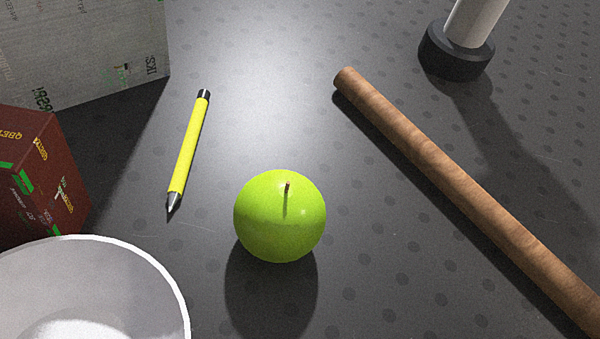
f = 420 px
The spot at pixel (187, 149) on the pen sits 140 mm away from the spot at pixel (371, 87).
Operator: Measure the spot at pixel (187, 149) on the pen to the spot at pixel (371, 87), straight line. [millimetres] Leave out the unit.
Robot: 140
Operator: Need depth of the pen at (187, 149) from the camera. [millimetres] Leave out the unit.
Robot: 262
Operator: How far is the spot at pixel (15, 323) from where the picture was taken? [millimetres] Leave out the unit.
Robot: 189
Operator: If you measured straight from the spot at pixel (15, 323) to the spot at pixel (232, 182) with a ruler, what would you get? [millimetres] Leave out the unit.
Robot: 129
